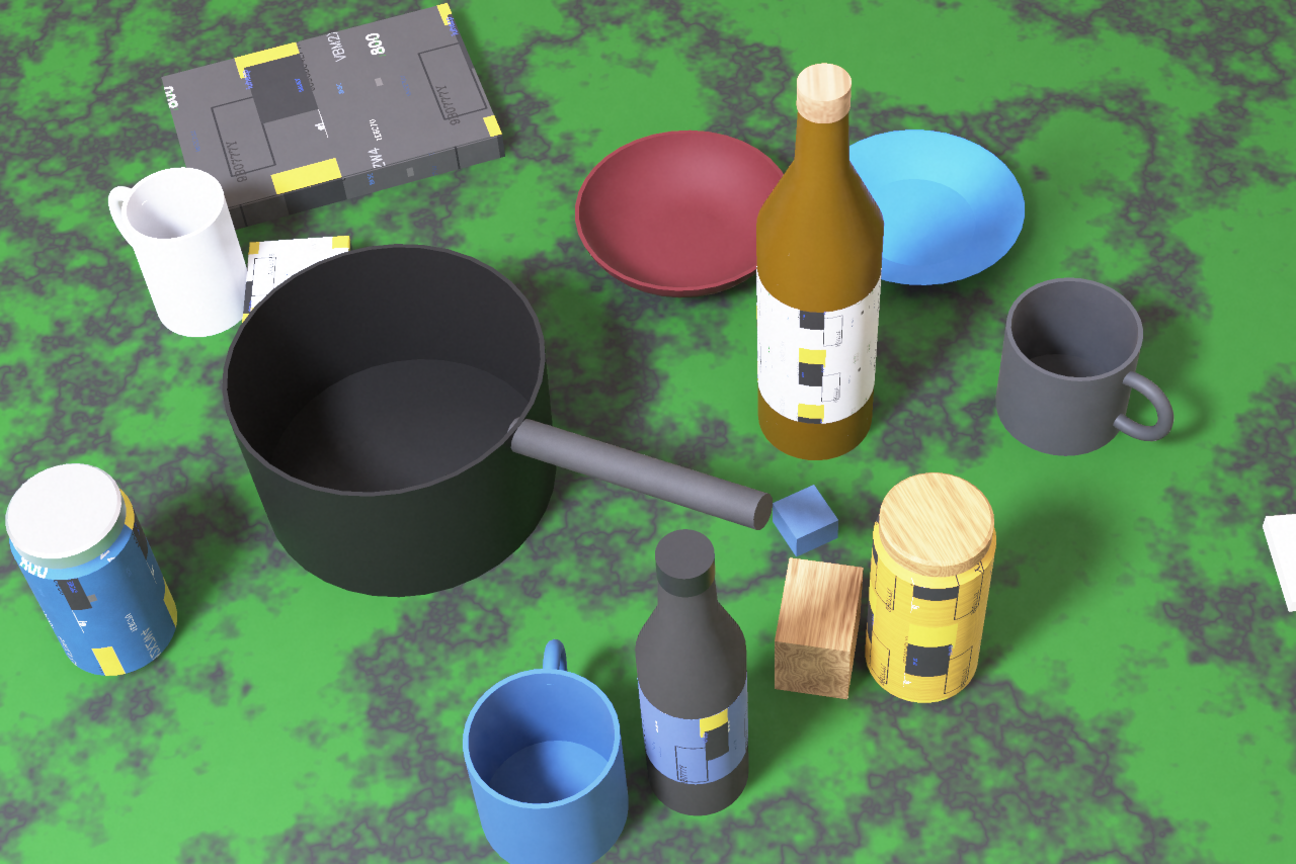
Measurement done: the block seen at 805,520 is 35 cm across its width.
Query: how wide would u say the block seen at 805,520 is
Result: 35 cm can't be right. It looks like about 35mm.
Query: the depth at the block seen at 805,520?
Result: I'd say 1285mm.
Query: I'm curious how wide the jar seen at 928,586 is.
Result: Somewhere near 66mm.
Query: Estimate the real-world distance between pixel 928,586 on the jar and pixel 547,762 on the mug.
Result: approx 258mm
